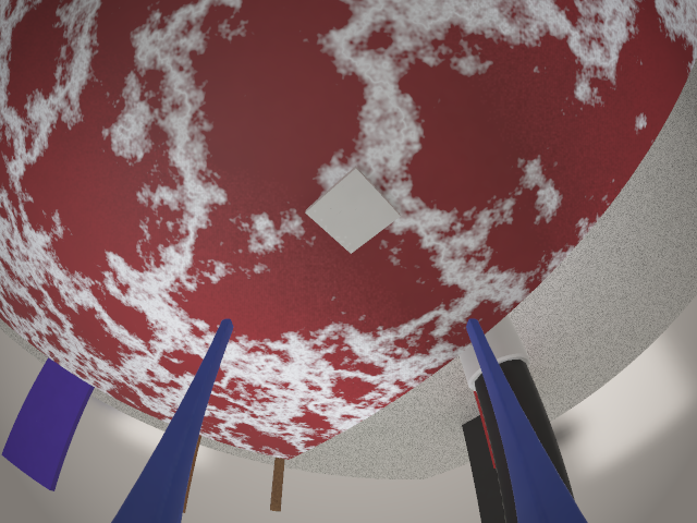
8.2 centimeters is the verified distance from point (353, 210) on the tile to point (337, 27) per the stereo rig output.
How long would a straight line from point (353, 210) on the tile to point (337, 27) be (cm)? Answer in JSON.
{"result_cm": 8.2}

